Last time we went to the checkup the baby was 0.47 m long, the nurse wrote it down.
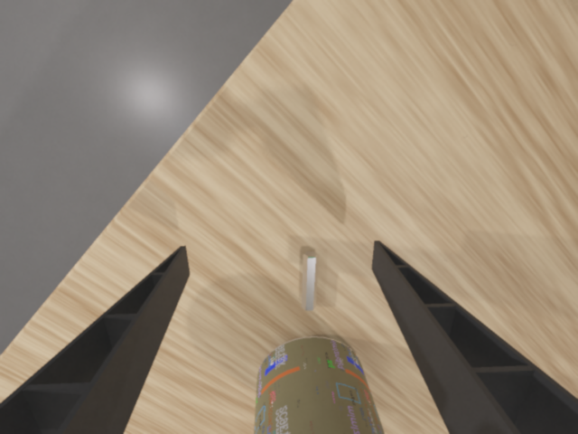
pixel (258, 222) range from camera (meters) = 0.181
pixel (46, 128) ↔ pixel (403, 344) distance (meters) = 0.873
